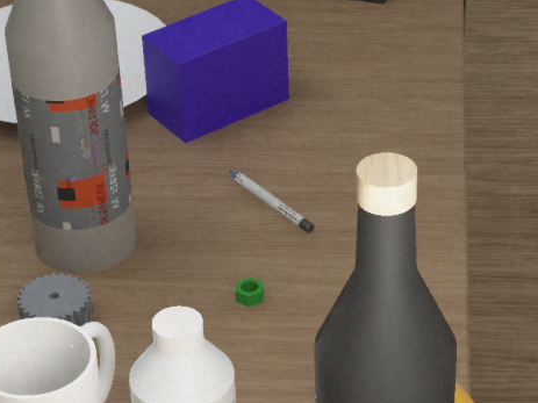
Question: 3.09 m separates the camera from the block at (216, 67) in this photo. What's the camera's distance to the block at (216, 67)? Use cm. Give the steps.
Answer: Depth = 309.0 cm (as stated)
So the depth is 309.0 cm.
